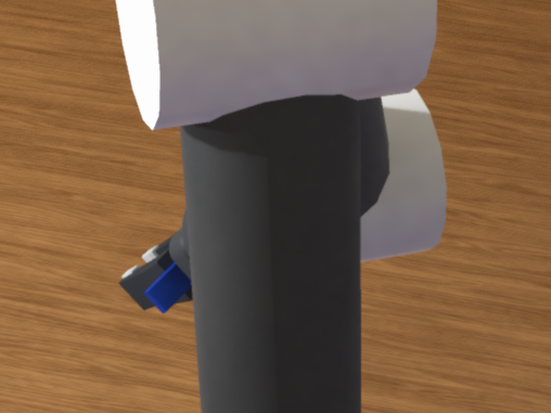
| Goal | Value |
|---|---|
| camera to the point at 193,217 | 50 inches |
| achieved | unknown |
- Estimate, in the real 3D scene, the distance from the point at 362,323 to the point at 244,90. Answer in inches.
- 61.9 inches
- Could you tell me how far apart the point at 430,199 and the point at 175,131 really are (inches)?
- 68.2 inches
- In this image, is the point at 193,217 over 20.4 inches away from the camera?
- Nope
